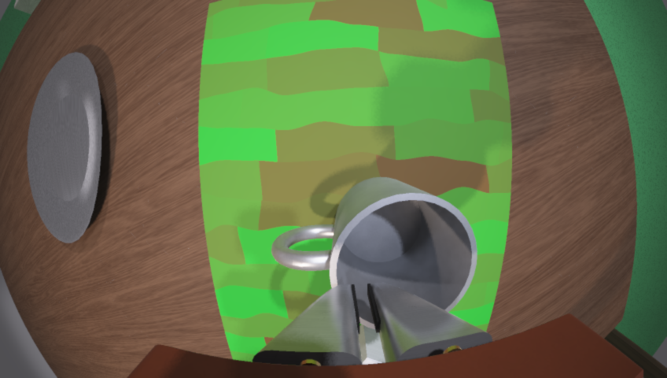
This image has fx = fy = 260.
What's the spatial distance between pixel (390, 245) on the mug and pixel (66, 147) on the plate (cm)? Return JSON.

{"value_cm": 40.2}

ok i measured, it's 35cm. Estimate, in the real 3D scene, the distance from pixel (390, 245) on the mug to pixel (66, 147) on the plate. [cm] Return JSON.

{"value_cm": 35}

